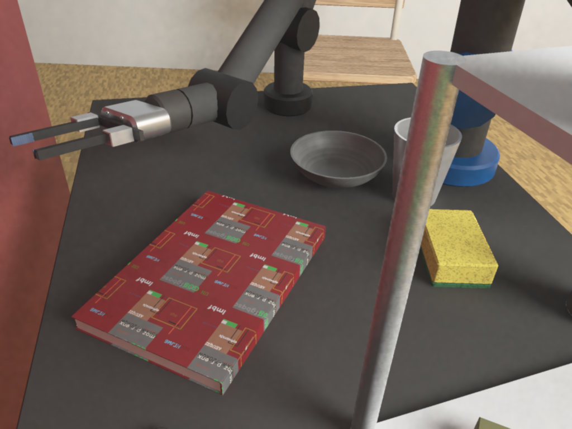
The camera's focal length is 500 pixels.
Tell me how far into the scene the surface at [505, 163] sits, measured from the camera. About 2128 mm.
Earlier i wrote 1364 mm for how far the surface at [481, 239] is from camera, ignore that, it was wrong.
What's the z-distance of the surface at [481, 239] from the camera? About 575 mm.
